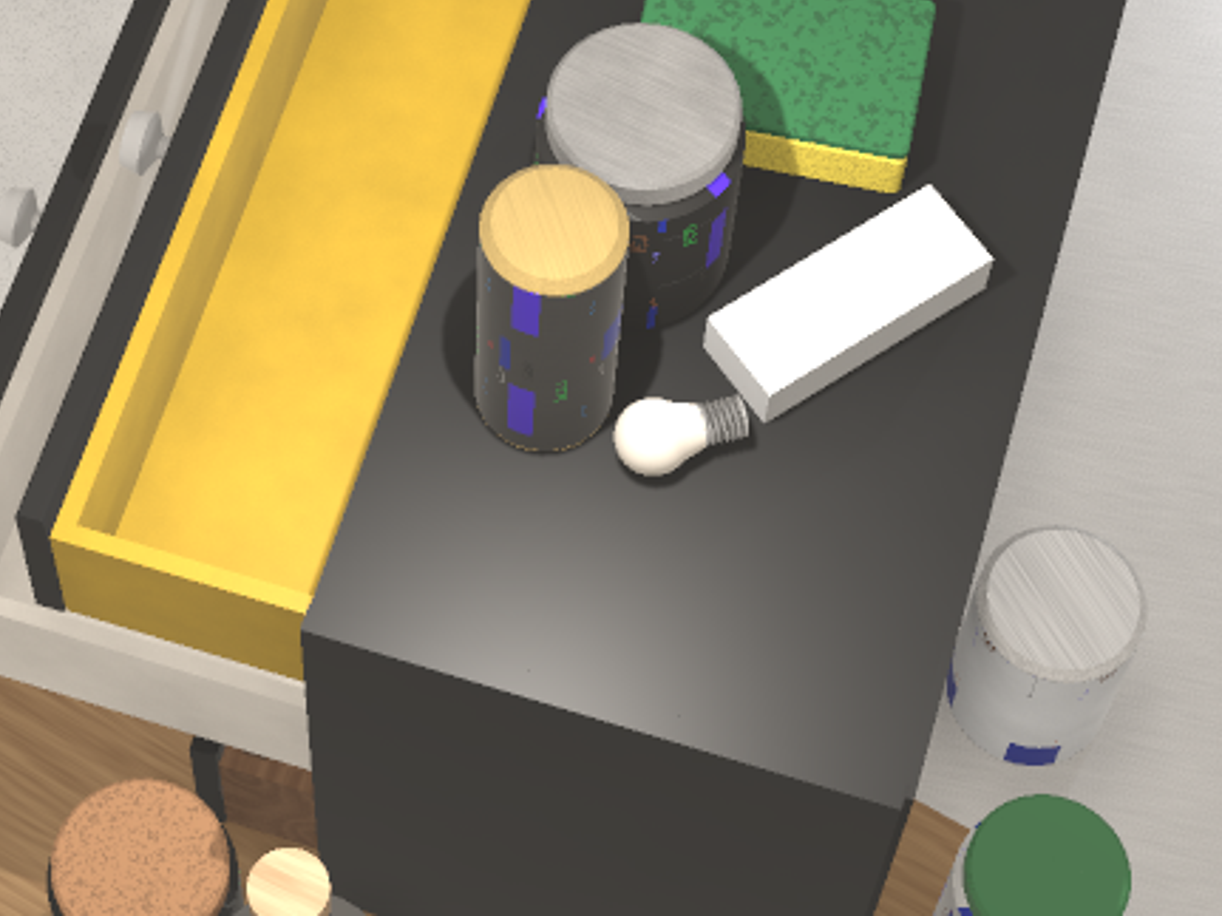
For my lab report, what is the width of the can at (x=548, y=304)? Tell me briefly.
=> The can at (x=548, y=304) measures 0.05 m across.
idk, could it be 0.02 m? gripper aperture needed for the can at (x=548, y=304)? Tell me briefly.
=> Measured across, the can at (x=548, y=304) comes to 0.05 m.
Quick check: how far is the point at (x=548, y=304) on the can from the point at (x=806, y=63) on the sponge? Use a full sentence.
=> The vector from the point at (x=548, y=304) on the can to the point at (x=806, y=63) on the sponge has a length of 0.21 m.
